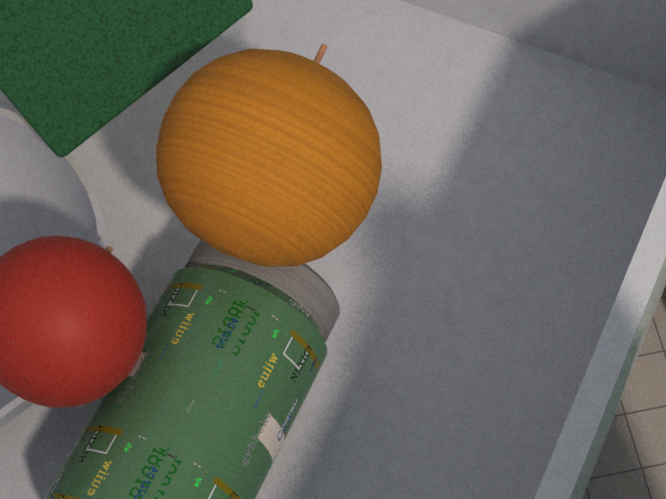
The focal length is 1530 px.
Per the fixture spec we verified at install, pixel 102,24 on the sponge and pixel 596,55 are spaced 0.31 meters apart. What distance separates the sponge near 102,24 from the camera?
0.788 meters.
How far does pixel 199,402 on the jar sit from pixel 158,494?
0.049 meters.
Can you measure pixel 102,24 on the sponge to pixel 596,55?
0.31 meters.
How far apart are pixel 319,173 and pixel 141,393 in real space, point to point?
0.142 meters.
